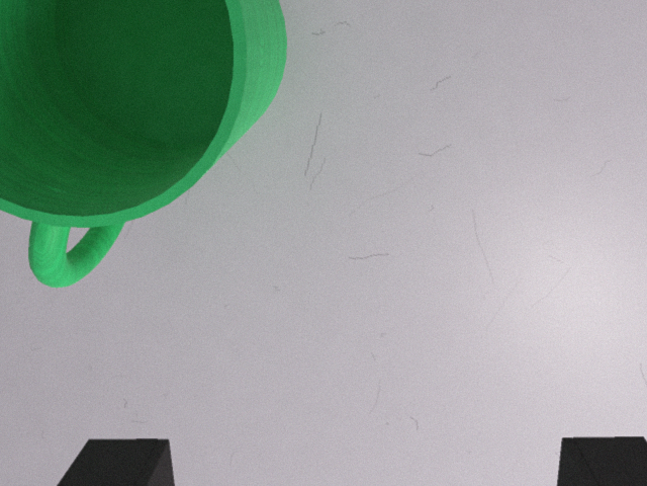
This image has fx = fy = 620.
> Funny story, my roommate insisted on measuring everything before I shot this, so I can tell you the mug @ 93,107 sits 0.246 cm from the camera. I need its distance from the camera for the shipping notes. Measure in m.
It looks closer to 0.246 meters, so I'd double-check that 0.246 cm.
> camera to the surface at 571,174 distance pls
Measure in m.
About 0.261 meters.
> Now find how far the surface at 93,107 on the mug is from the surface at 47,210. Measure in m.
0.1 meters or so.
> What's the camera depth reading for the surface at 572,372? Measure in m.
Estimated at 0.291 meters.
